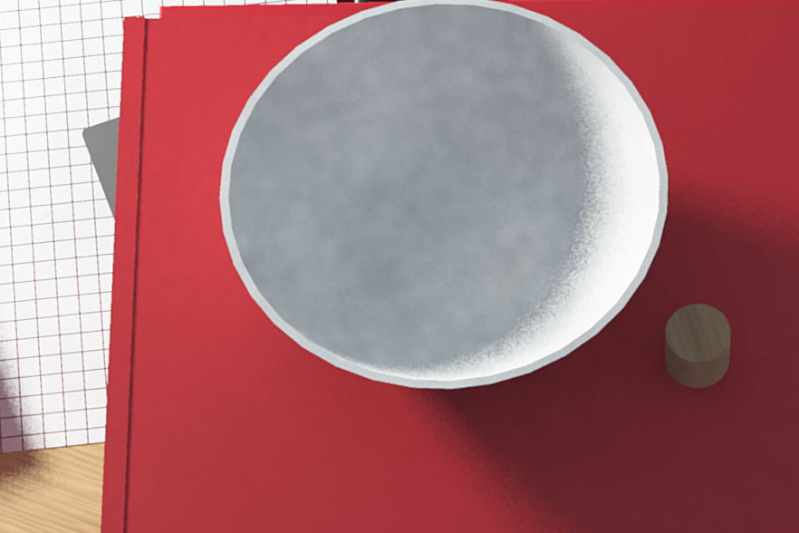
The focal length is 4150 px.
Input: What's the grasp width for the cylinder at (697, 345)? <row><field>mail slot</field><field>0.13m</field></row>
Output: 0.02m
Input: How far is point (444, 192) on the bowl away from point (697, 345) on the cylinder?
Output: 0.11m
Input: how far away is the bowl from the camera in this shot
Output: 1.49m
